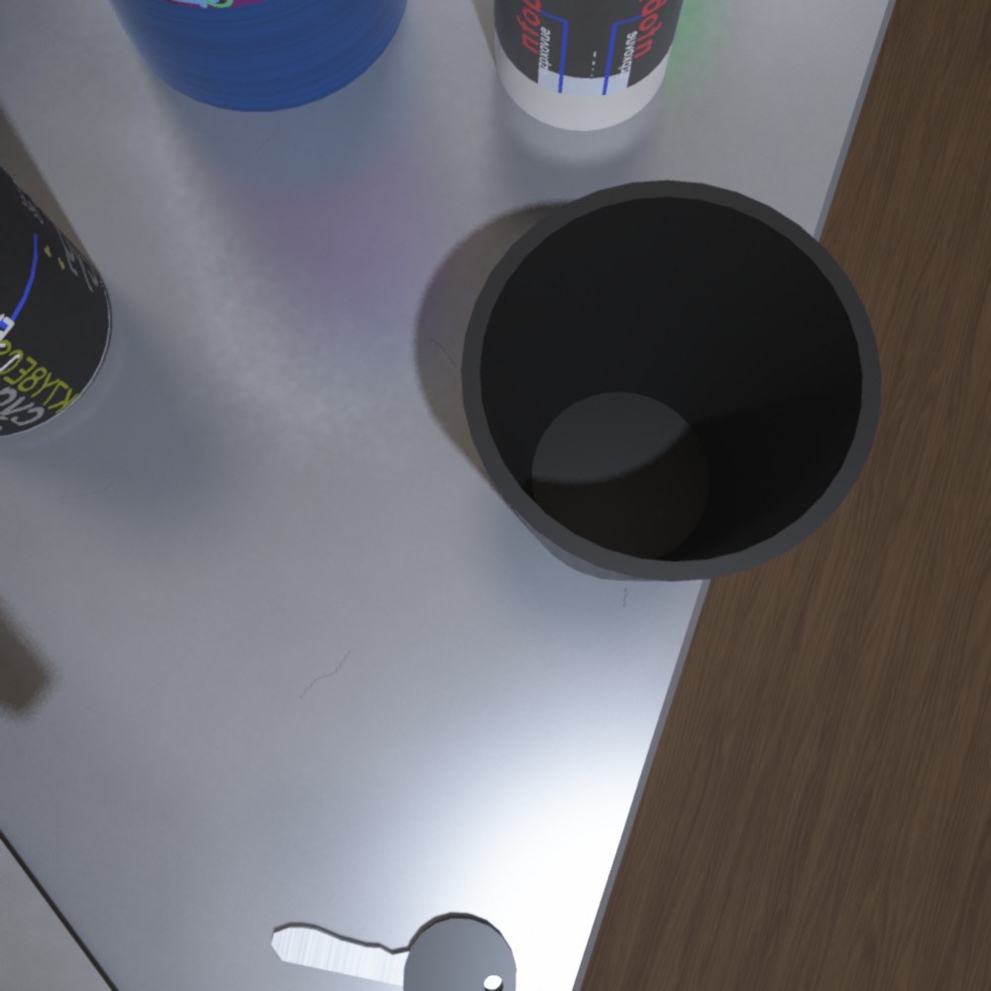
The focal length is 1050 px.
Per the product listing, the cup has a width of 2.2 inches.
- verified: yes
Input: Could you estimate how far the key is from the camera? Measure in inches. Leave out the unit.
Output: 7.3
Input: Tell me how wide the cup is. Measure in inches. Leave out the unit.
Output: 2.2
